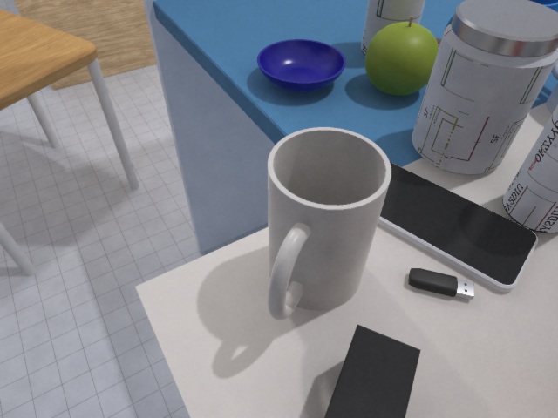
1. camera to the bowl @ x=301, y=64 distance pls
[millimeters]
Approx. 507 mm.
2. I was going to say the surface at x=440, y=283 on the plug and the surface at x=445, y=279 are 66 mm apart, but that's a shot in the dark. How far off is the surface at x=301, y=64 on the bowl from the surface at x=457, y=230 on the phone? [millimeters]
Approx. 291 mm.
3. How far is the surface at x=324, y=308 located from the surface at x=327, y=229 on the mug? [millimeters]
Approx. 87 mm.
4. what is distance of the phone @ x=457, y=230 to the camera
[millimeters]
Approx. 325 mm.
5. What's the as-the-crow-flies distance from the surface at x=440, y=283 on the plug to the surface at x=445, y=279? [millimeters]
Approx. 5 mm.
